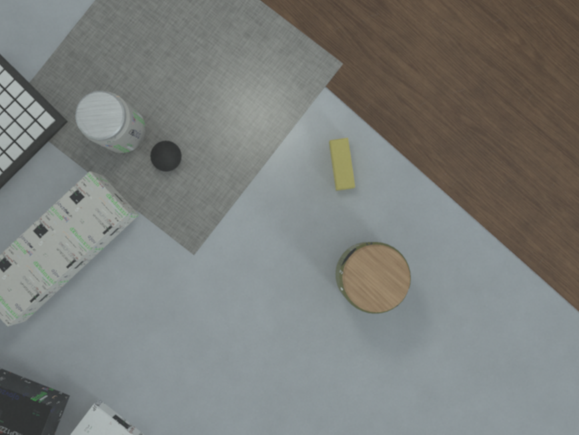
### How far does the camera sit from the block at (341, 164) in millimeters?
roughly 1057 millimeters

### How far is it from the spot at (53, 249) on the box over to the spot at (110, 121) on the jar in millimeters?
roughly 178 millimeters

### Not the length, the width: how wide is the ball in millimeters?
roughly 38 millimeters

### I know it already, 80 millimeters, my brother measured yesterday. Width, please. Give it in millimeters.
80 millimeters

